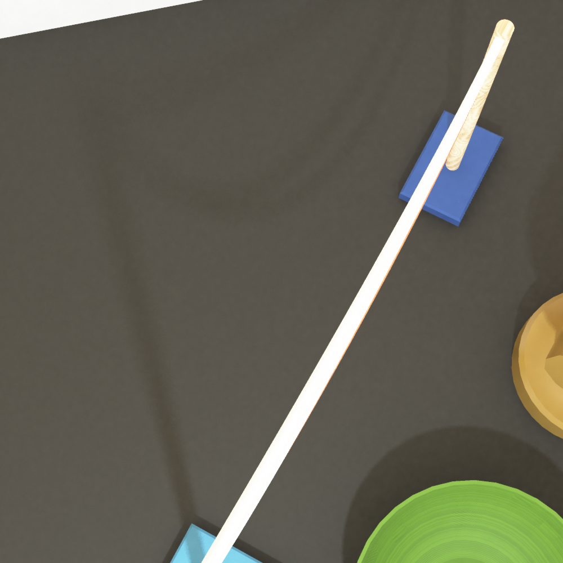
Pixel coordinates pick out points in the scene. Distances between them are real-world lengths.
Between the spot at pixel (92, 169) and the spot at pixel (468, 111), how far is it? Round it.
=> Roughly 39 centimetres.
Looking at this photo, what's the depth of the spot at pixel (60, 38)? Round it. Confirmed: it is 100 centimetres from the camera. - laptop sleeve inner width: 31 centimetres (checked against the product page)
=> 100 centimetres.
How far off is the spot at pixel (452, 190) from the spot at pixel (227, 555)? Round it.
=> Roughly 40 centimetres.
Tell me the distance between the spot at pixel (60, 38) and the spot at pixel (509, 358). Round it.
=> Roughly 56 centimetres.
